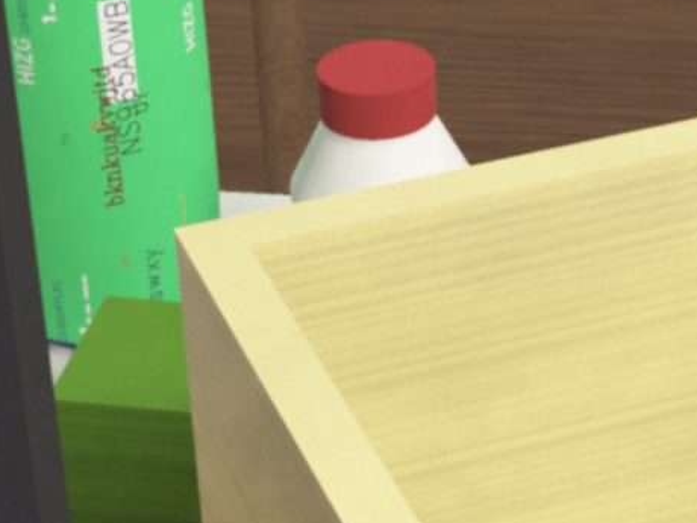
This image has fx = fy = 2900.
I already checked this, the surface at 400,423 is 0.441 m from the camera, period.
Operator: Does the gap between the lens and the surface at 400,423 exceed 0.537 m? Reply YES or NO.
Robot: NO.
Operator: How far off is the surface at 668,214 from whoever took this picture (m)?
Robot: ~0.438 m.
